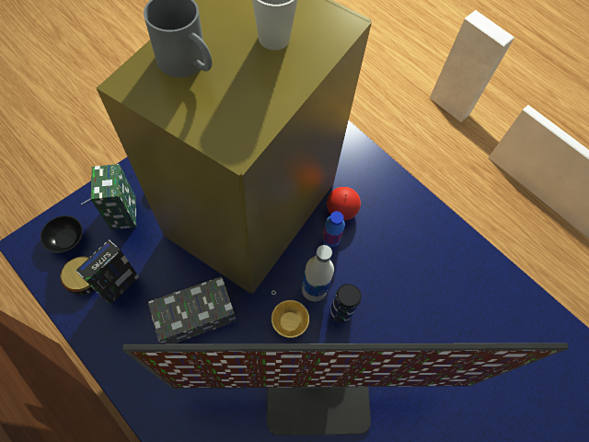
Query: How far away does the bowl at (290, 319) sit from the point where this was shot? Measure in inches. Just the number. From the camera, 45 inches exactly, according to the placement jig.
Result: 45
